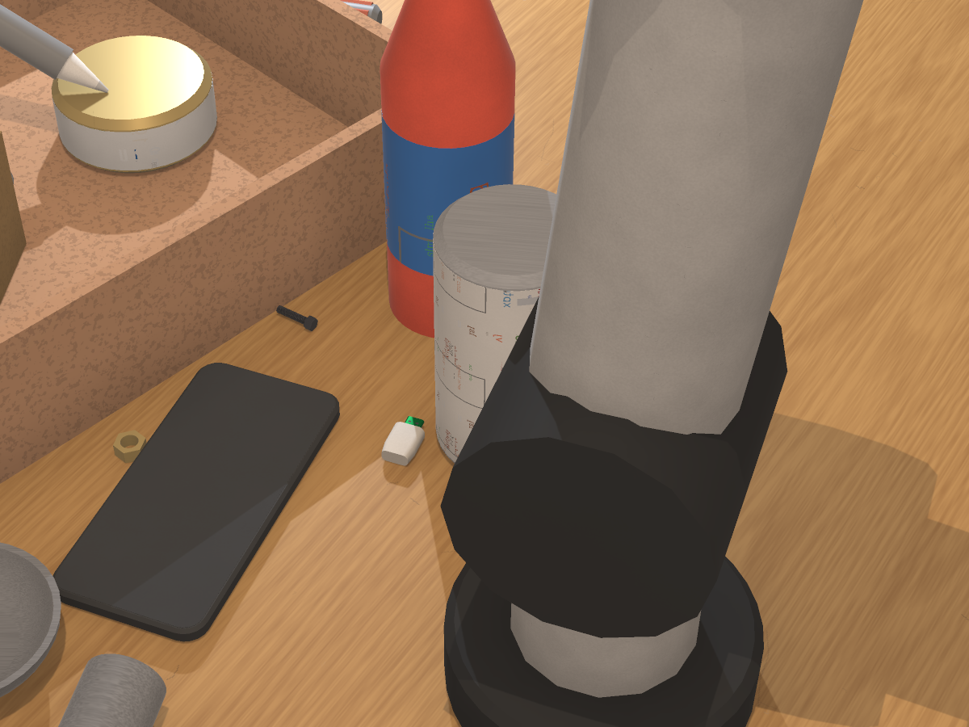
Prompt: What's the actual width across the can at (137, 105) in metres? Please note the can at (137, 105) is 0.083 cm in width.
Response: That 0.083 cm doesn't fit this picture. I'd estimate 0.083 m.

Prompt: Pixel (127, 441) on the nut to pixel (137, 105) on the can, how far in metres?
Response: I'd say 0.212 m.

